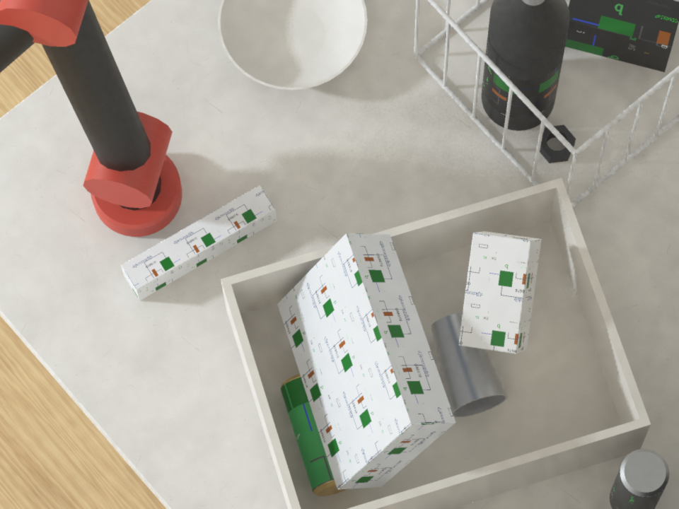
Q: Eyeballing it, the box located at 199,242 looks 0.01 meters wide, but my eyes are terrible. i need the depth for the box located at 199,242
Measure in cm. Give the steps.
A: True span ≈ 4.8 cm
Opposite edges: (190, 225), (209, 260)
Span in pixels = √((209 − 190)² + (260 − 225)²) = 40 px
Focal length ≈ 2460 px
Depth = focal length × true span / span in pixels = 2460 × 4.8 / 40 = 295.2 cm
